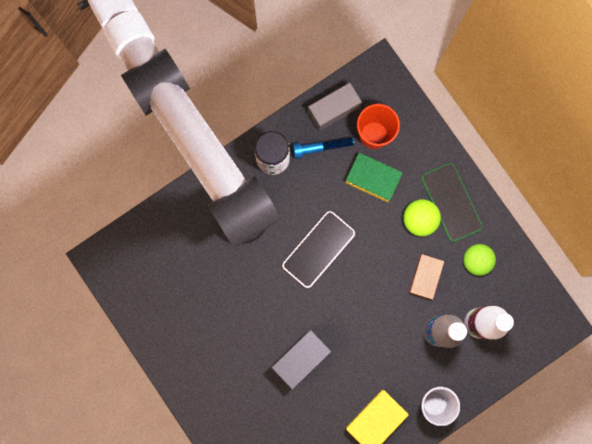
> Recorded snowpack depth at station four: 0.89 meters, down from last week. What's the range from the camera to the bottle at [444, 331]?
Around 1.75 meters
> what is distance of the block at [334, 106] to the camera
Around 1.92 meters
